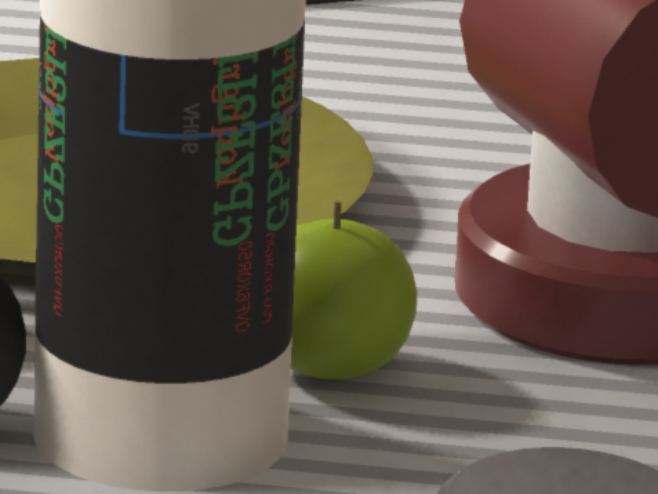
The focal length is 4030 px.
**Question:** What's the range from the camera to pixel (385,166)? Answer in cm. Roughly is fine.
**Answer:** 164

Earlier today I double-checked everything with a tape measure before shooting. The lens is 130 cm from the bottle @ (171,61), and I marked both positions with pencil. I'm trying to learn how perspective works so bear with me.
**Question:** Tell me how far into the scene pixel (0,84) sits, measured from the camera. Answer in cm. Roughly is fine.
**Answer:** 167

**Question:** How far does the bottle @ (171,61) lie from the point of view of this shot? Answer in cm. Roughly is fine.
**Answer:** 130

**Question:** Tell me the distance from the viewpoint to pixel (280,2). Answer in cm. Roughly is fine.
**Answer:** 131

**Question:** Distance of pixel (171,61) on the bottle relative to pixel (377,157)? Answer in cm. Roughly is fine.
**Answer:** 36

